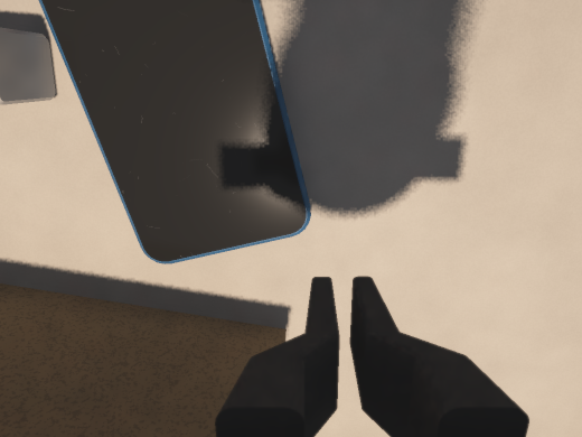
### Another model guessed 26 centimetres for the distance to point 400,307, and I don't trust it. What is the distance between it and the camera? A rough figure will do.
approximately 20 centimetres

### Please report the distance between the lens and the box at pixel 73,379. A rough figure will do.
approximately 15 centimetres

